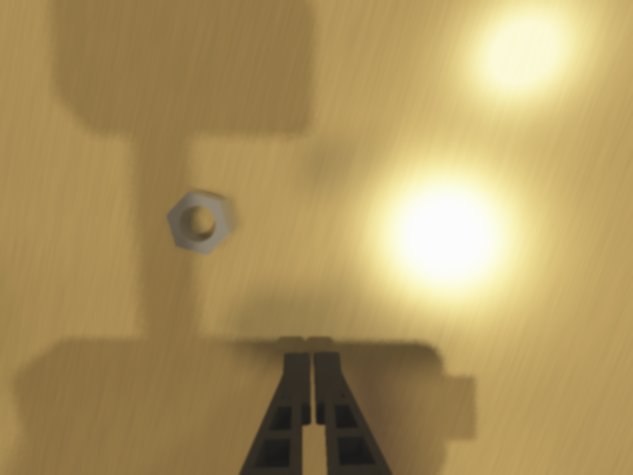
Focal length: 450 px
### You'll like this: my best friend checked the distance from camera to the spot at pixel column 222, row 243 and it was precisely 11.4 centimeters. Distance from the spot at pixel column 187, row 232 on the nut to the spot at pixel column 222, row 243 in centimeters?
I get 0.9 cm.

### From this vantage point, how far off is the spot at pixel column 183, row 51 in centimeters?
10.8 cm from the camera.

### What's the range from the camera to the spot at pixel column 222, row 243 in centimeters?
11.4 cm from the camera.

